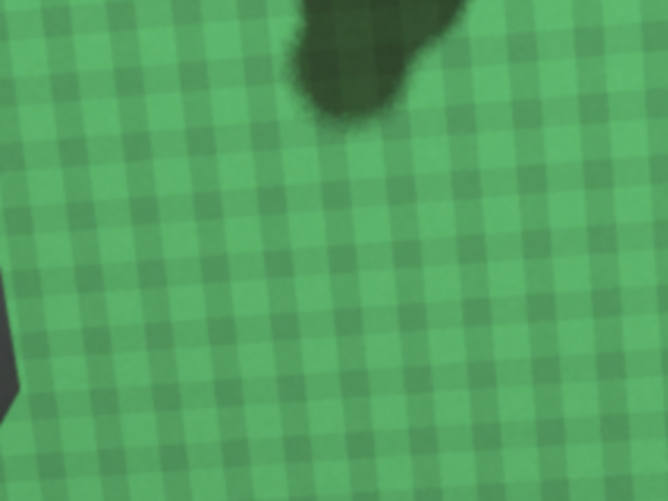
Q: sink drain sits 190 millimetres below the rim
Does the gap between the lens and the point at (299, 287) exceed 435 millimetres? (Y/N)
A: N
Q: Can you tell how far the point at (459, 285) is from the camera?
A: 302 millimetres
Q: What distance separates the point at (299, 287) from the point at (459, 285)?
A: 43 millimetres
